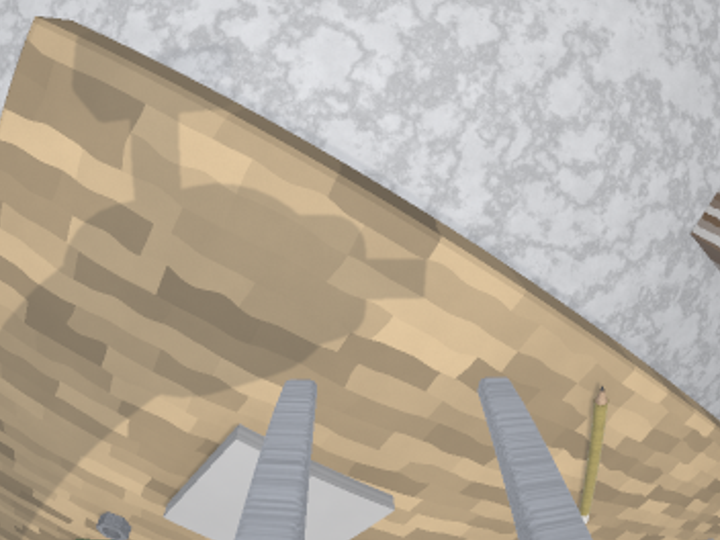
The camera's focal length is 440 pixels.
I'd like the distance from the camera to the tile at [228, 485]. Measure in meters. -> 0.186
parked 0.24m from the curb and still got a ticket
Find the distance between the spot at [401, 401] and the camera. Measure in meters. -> 0.179
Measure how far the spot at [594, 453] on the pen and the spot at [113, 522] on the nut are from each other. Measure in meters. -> 0.284
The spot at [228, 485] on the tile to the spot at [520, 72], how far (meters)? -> 0.932
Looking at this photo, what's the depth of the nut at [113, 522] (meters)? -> 0.209
